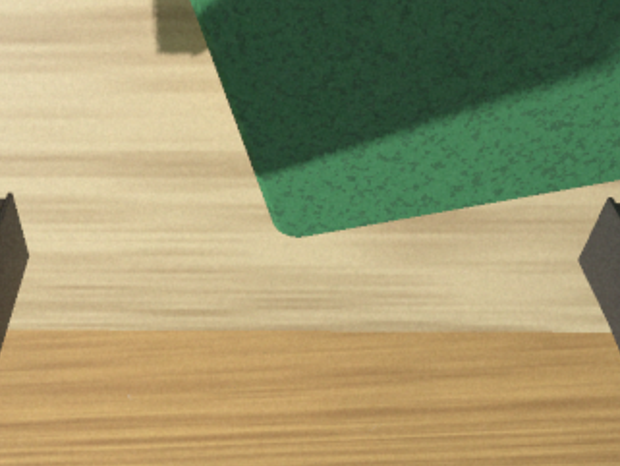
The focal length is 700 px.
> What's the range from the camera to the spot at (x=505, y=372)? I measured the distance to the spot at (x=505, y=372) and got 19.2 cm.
19.2 cm
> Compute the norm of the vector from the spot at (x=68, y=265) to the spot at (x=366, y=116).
9.1 cm
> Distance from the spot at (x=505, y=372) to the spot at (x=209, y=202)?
9.6 cm
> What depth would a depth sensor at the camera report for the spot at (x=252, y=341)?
17.6 cm
